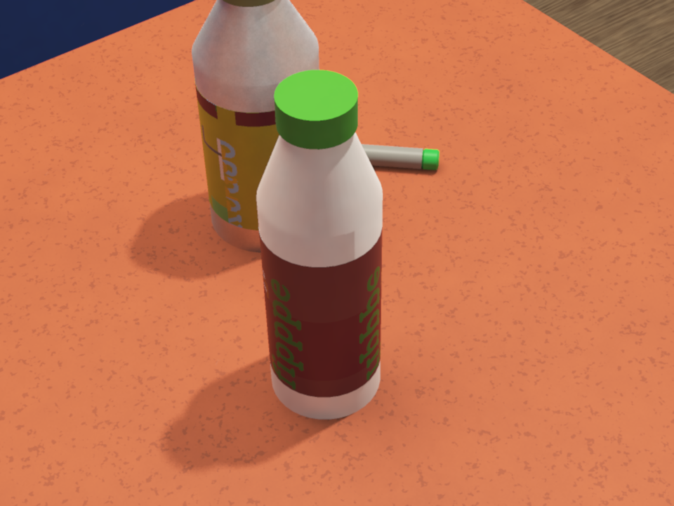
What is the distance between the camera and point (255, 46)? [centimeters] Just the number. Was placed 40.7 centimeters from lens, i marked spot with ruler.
40.7
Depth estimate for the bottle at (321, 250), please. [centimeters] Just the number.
35.3
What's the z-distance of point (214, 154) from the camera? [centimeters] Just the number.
44
